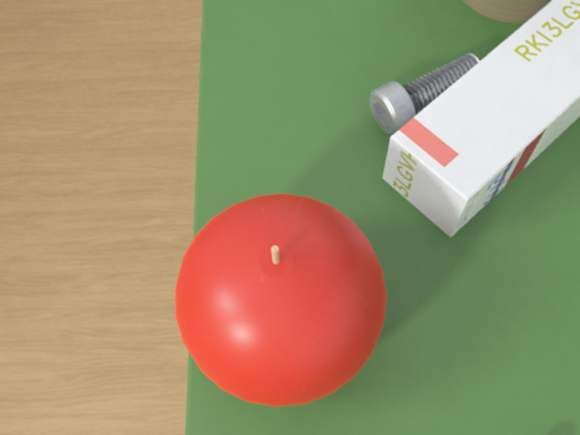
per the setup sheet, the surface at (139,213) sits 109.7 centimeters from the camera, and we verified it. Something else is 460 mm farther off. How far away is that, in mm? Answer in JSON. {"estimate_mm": 1557}
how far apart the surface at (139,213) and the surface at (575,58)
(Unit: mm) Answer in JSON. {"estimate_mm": 874}
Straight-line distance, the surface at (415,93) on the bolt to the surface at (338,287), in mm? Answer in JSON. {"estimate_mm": 138}
